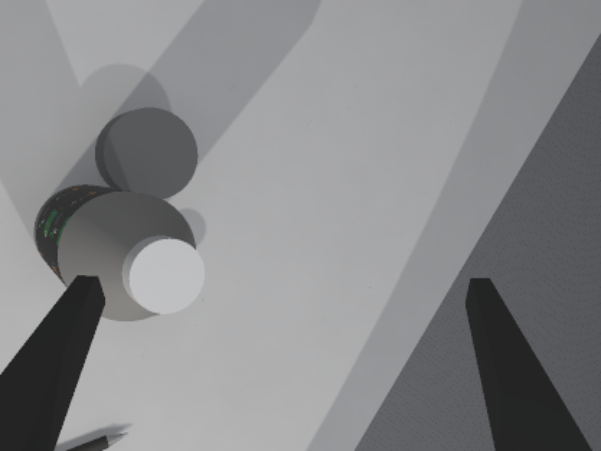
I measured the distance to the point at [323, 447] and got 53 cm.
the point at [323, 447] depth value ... 53 cm
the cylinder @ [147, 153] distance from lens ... 41 cm
